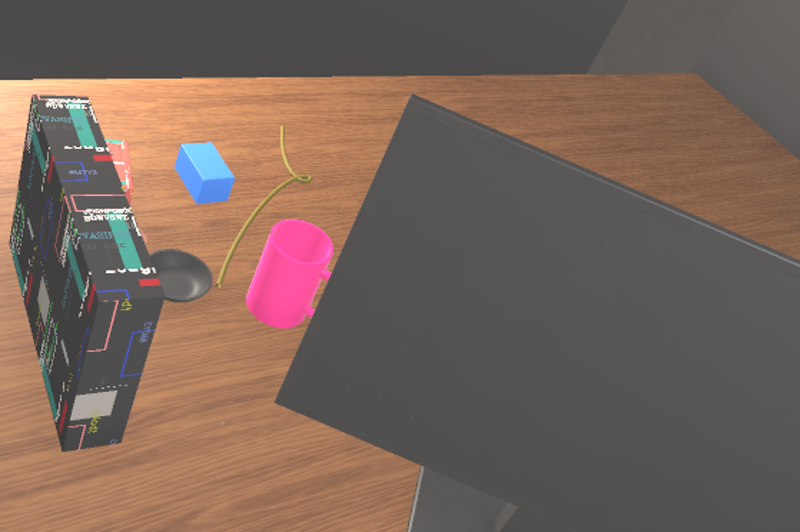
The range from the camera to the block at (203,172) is 1131 millimetres.
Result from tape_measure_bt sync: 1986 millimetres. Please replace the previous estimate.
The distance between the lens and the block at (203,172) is 1986 millimetres.
